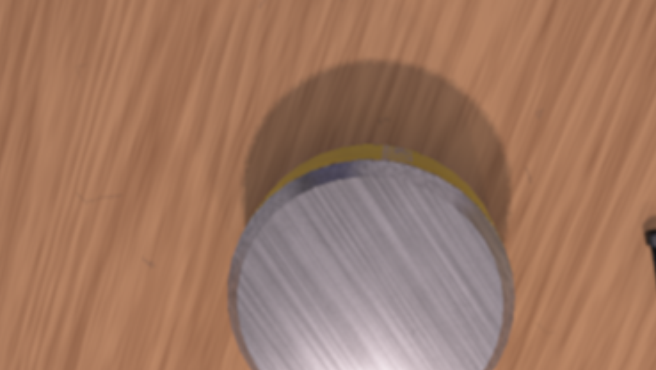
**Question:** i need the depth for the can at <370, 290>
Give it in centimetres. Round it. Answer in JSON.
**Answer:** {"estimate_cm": 21}

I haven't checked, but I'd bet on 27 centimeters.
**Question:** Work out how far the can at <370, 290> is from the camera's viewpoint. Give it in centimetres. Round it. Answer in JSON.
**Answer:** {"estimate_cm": 21}

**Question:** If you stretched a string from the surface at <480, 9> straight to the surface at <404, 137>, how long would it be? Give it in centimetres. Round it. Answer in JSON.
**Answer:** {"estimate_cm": 5}

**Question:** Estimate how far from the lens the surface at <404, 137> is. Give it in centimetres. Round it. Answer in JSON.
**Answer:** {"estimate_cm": 23}

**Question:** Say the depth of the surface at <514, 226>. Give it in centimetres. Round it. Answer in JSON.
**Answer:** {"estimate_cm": 24}

